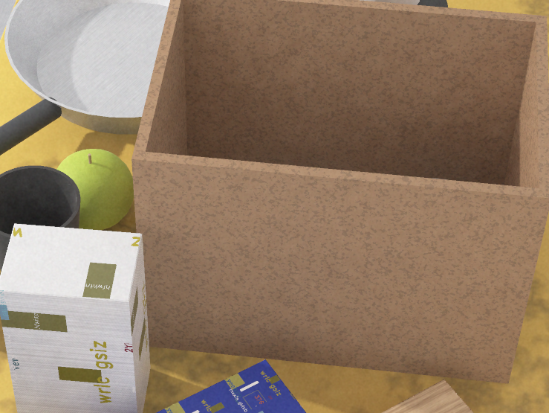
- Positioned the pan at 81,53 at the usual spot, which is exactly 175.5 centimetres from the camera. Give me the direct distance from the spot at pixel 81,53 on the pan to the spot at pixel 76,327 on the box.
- Approximately 55.2 centimetres
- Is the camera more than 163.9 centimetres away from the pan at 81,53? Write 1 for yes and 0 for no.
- 1
